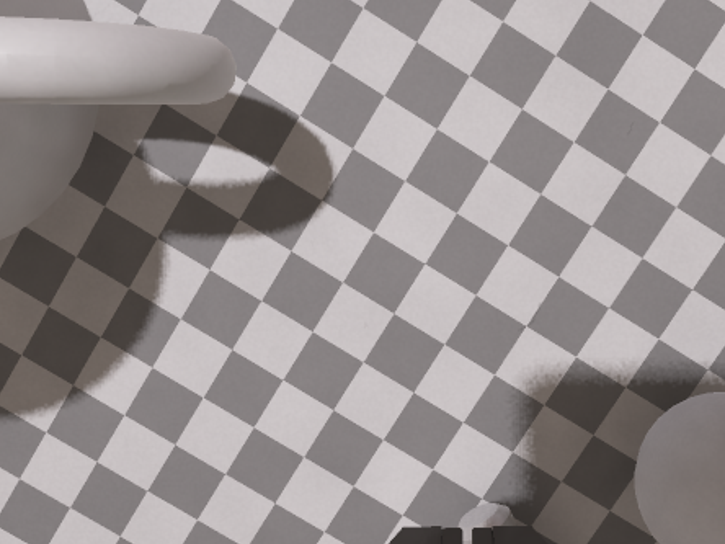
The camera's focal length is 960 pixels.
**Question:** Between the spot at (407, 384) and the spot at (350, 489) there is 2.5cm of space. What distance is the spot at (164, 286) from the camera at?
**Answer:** 19.4cm

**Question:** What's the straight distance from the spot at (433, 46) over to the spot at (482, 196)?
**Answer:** 3cm

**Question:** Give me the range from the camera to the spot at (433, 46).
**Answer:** 17.9cm

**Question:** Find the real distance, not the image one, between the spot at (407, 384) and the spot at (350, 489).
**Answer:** 2.5cm

